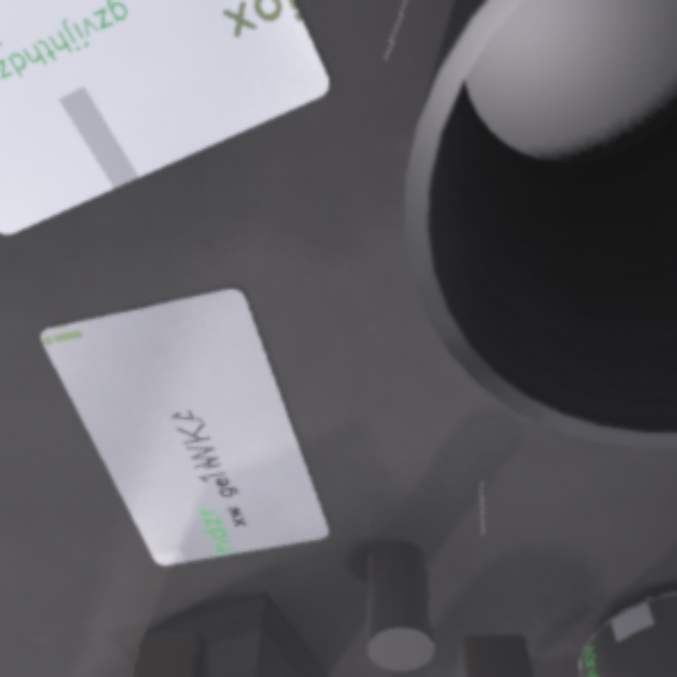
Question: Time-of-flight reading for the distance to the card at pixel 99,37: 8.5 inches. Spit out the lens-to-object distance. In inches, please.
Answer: It's 8.5 inches, as stated.

